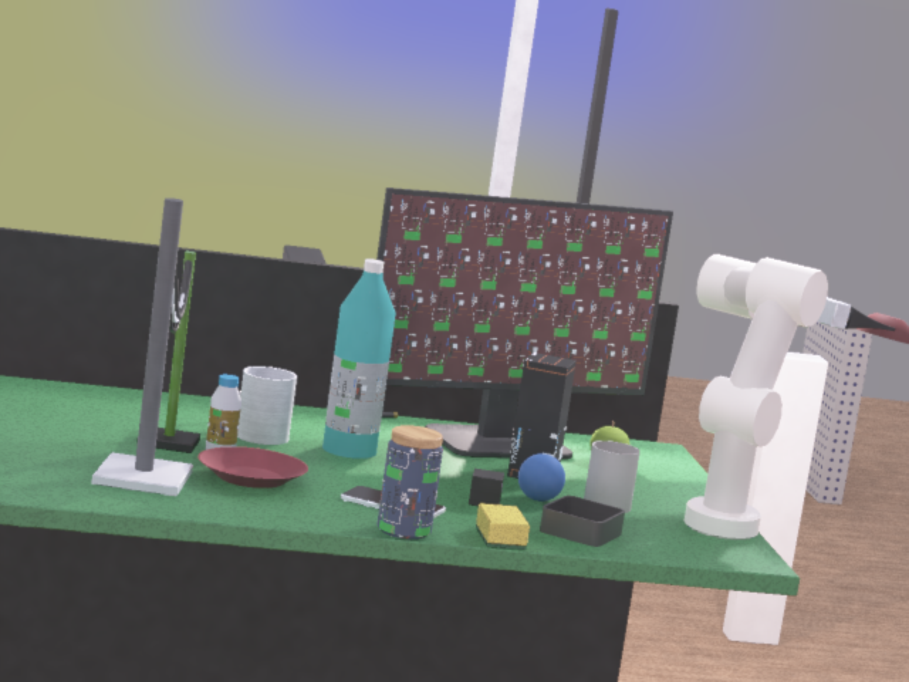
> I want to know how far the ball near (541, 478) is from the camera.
The camera is 3.24 metres from the ball near (541, 478).
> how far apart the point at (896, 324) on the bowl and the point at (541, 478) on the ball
That's roughly 0.71 metres.
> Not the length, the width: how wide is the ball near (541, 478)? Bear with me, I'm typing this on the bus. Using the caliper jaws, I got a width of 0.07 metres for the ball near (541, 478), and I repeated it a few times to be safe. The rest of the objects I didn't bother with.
0.07 metres
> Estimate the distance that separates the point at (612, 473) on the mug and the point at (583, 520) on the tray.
It comes to 0.19 metres.
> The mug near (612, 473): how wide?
0.07 metres
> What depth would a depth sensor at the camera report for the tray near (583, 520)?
The depth is 3.11 metres.
